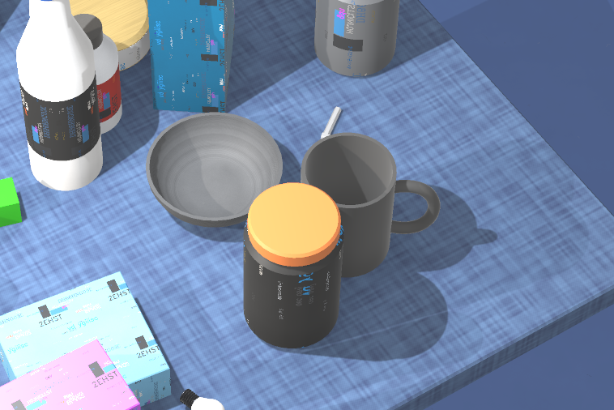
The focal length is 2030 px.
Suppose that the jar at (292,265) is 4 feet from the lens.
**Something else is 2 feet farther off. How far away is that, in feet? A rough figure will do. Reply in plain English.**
That comes to 6 feet.

